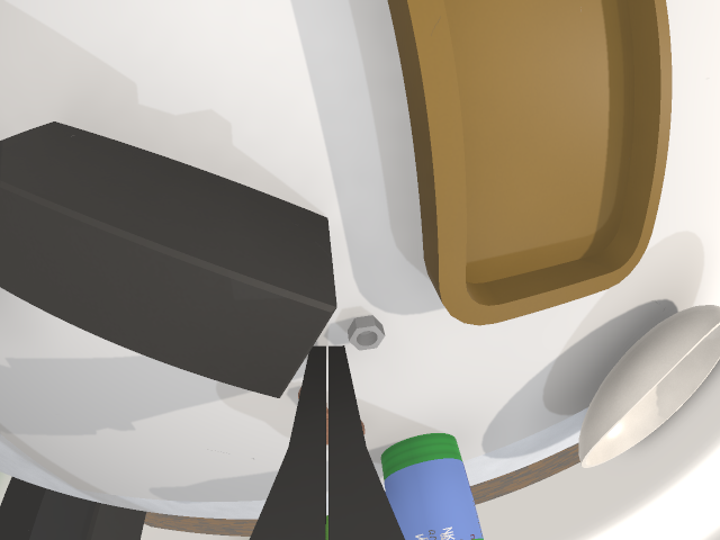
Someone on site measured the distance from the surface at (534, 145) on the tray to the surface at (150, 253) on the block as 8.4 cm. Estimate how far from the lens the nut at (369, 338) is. ~9.8 cm
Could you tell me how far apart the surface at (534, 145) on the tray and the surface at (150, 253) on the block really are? 8.4 cm
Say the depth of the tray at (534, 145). ~7 cm
